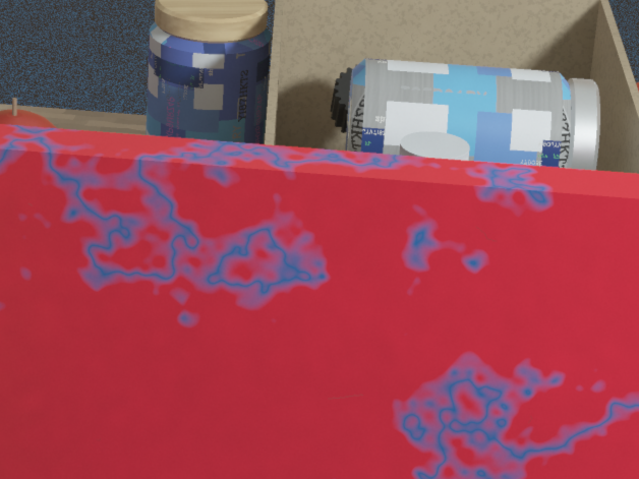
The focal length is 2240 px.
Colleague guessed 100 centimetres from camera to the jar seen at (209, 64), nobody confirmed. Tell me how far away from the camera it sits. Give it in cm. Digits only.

130

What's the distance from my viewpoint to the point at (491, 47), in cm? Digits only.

137.4

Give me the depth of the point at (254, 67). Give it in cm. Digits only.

131.4

